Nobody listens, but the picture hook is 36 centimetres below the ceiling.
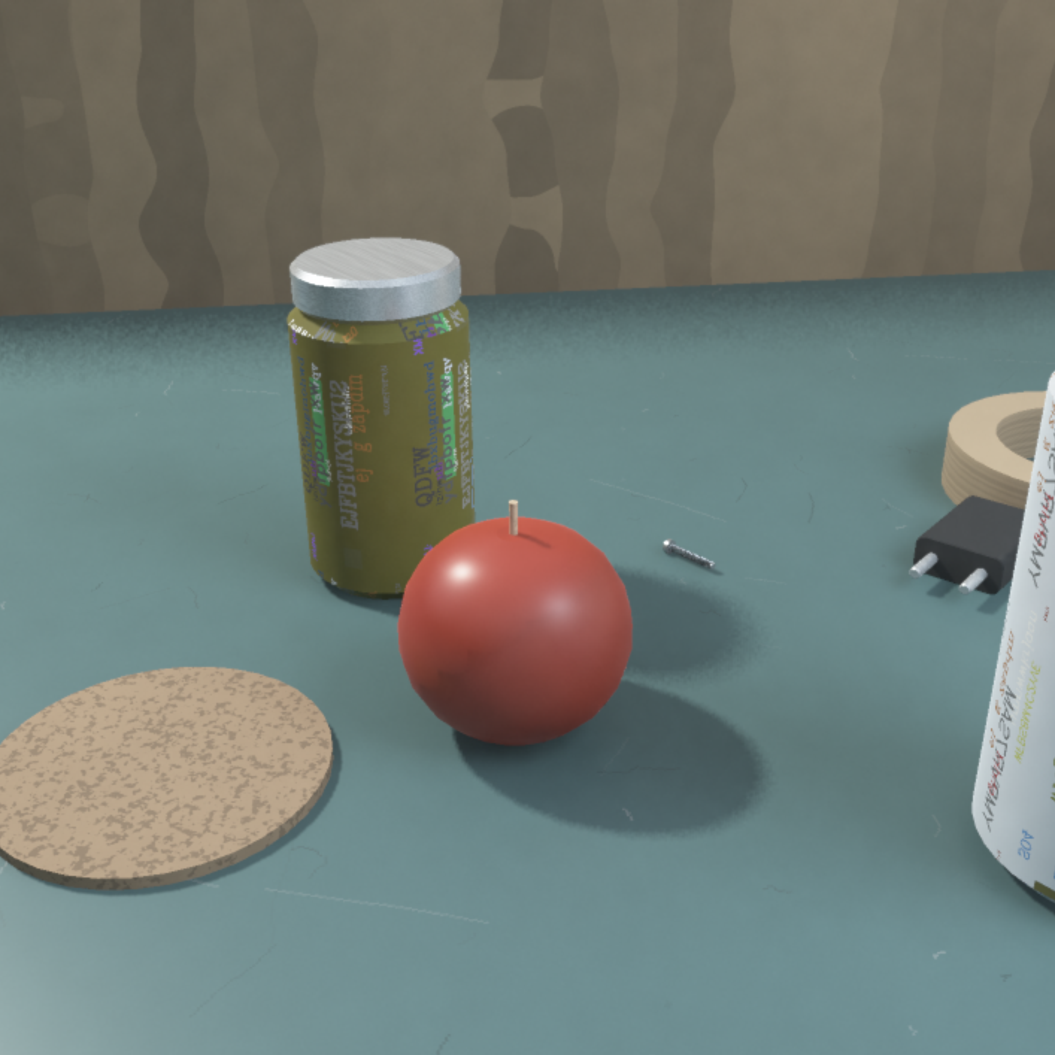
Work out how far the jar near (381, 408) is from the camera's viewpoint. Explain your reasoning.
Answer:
True size ≈ 6.0 cm
Edges: (297, 424), (470, 412)
Size in the image = √((470 - 297)² + (424 - 412)²) = 173 px
Focal length ≈ 1320 px
Distance from the camera = focal length · true size / size in the image = 1320 · 6.0 / 173 = 45.8 cm
